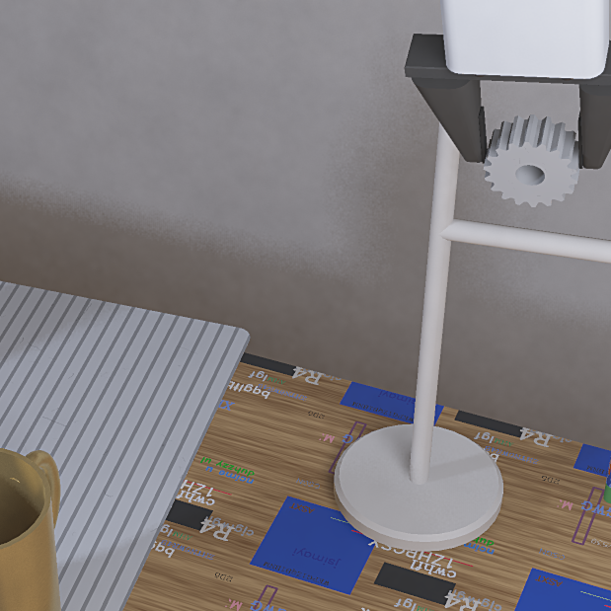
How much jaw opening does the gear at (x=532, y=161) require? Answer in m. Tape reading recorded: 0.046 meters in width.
0.046
